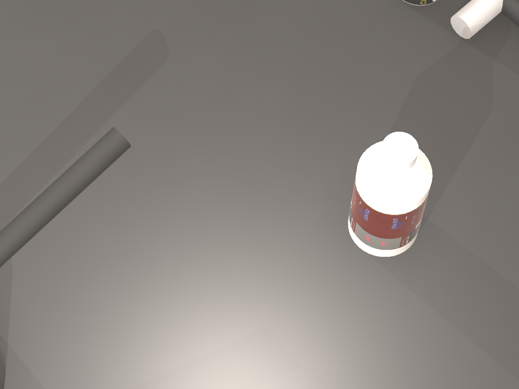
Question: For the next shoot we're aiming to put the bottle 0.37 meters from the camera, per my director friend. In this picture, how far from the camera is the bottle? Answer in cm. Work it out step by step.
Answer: Physical span ~ 6.2 cm
Endpoints: (353, 186), (426, 201)
Span in pixels = sqrt((426 - 353)**2 + (201 - 186)**2) = 75 px
Focal length ~ 1500 px
Distance from the camera = focal length * physical span / span in pixels = 1500 * 6.2 / 75 = 124.0 cm
